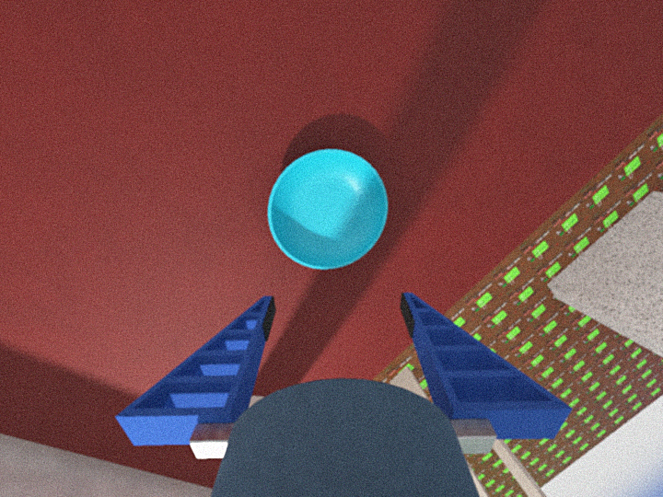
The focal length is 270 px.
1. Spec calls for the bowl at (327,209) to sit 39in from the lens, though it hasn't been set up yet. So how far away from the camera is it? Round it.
Roughly 13in.
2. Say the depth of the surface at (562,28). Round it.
Depth: 12in.
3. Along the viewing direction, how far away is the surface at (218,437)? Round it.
Maybe 3in.
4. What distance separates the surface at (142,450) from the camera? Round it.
The camera is 16in from the surface at (142,450).
